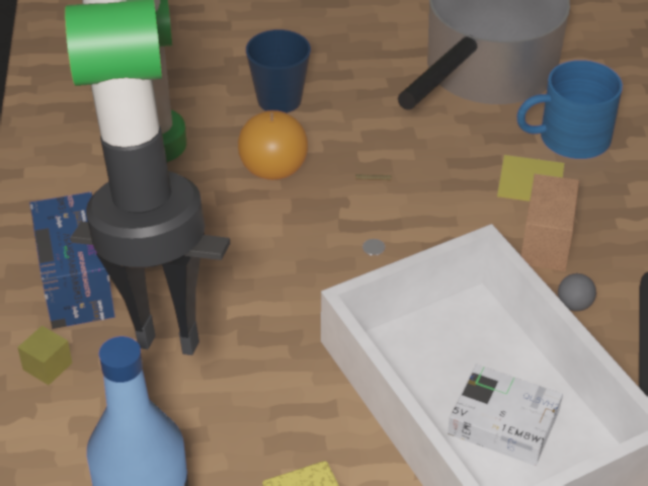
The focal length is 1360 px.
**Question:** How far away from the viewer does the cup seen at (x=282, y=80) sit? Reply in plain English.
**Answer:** The depth is 159.5 cm.

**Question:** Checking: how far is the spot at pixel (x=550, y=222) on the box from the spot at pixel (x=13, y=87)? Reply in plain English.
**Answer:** About 69.3 cm apart.

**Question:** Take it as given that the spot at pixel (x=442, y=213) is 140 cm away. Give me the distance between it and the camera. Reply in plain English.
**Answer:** Depth: 140 cm.

